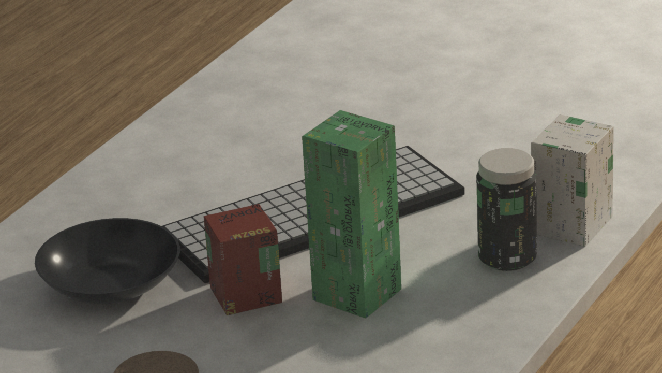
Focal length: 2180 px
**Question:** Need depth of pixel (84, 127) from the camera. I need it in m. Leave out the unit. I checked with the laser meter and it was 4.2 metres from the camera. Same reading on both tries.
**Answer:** 4.2

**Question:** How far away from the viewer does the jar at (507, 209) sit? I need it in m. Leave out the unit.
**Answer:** 2.45

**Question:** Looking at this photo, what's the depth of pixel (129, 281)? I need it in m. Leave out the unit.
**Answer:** 2.51

